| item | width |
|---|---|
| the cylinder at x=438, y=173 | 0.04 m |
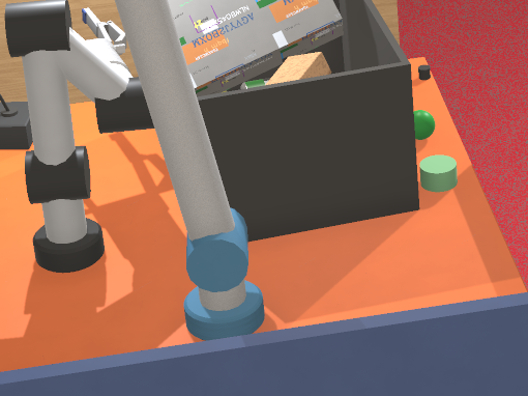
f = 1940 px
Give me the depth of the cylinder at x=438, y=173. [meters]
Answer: About 2.19 m
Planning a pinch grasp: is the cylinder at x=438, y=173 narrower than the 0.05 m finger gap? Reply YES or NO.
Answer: YES
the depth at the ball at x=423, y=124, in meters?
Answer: About 2.29 m
